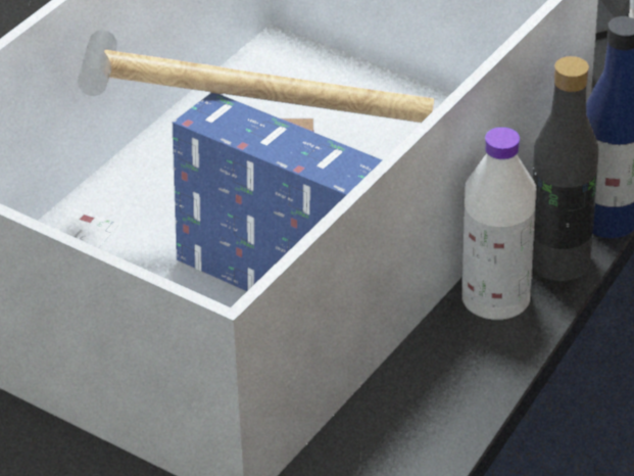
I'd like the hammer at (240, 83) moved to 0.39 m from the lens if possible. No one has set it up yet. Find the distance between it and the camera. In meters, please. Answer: 2.05
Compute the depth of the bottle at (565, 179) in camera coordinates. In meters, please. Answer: 2.02
